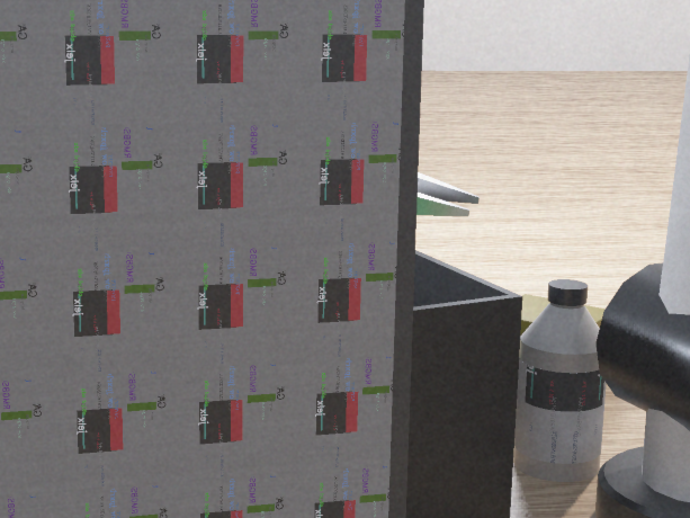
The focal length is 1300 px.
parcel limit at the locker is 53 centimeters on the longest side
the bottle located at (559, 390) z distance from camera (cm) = 99
